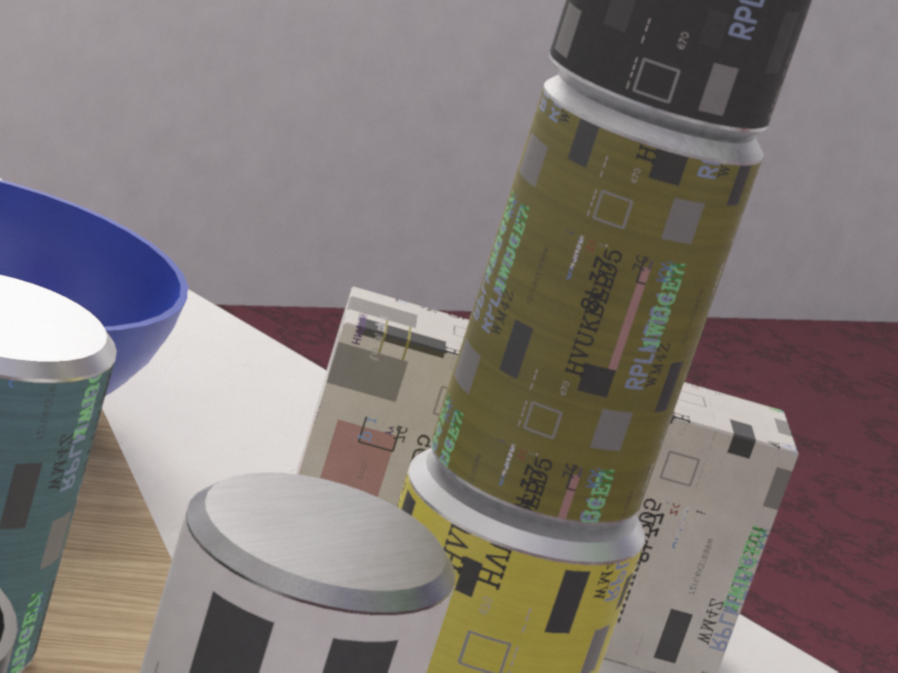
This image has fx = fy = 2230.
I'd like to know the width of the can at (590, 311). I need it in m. 0.064 metres
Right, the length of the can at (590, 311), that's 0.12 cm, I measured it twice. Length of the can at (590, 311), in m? I think there's been a mix-up: it looks like 0.12 metres, not 0.12 cm.
